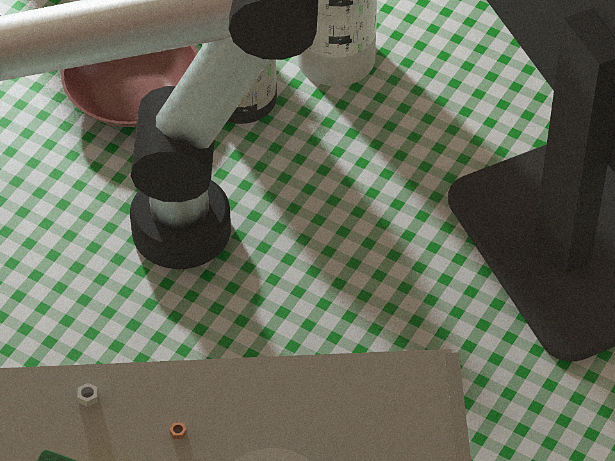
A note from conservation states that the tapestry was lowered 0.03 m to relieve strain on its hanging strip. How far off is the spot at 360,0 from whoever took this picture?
1.88 m
